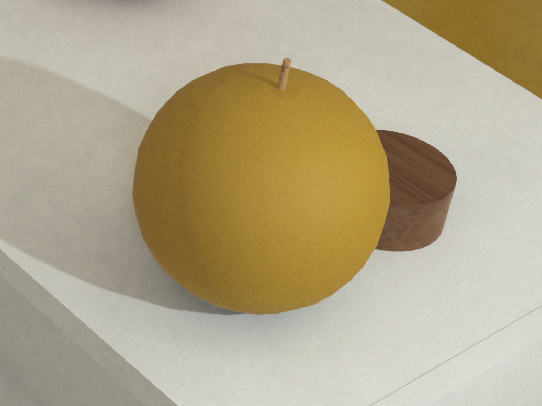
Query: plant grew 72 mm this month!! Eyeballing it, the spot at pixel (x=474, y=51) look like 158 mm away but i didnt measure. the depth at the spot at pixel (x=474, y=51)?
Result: 2714 mm
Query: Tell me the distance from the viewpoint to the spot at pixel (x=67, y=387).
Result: 664 mm
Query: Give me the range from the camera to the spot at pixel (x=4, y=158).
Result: 561 mm
